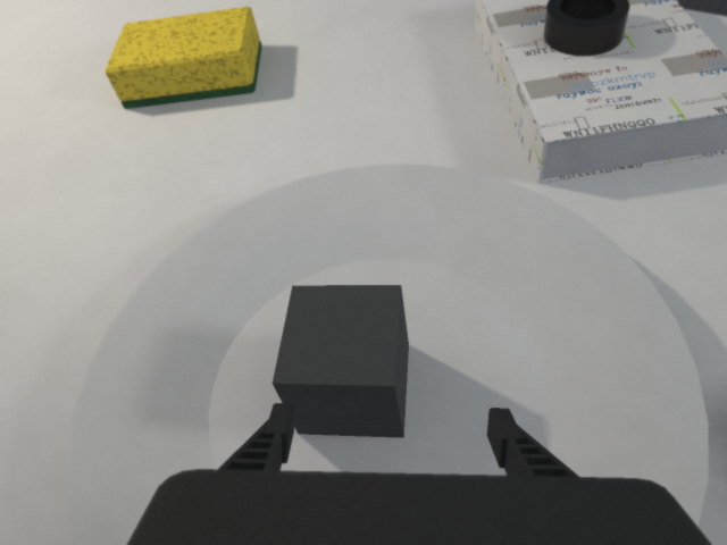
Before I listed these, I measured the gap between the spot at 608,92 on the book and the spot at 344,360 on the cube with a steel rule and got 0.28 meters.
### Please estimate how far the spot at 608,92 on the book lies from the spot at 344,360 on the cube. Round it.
It comes to 0.28 meters.

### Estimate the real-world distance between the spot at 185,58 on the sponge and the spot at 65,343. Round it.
It comes to 0.26 meters.

